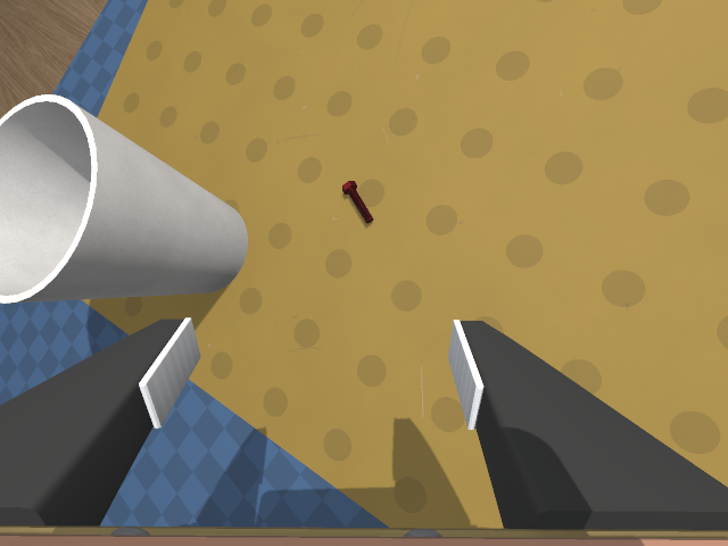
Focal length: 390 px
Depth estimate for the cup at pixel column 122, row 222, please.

15.5 cm

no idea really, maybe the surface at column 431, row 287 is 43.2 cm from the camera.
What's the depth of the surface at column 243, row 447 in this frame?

22.7 cm

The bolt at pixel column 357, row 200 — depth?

21.6 cm

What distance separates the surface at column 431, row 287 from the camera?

20.1 cm

